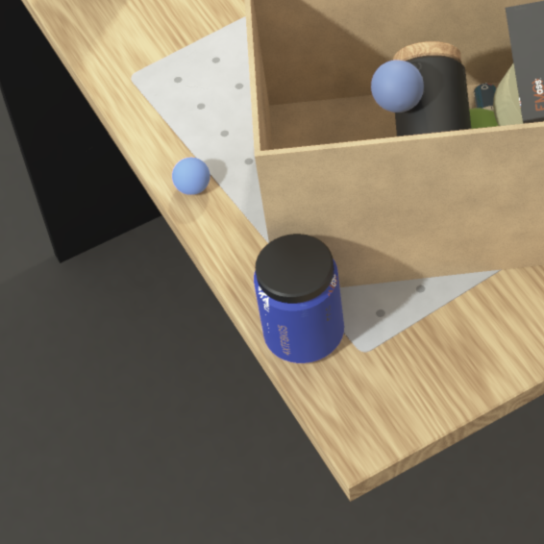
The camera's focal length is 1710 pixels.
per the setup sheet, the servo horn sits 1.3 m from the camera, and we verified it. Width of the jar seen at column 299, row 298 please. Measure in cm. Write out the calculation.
Distance ≈ 162.2 cm
Edge pixels: (258, 305), (339, 291)
Apparent size = √((339 − 258)² + (305 − 291)²) = 82 px
Real size = distance × apparent size ÷ focal length = 162.2 × 82 ÷ 1710 = 7.8 cm
